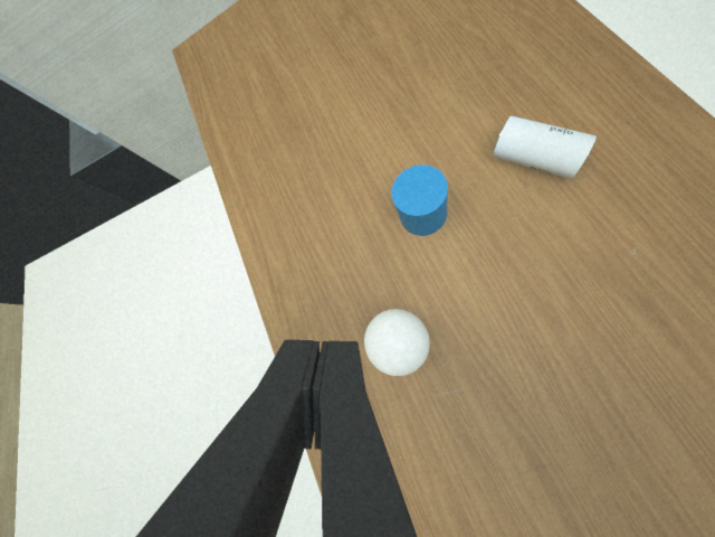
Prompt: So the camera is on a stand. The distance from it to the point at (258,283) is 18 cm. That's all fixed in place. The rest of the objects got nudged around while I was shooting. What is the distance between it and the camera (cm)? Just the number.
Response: 18

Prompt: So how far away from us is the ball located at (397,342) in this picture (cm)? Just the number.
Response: 12

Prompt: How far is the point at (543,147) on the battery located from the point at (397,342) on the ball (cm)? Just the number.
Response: 11

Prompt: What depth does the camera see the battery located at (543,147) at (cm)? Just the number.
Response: 13

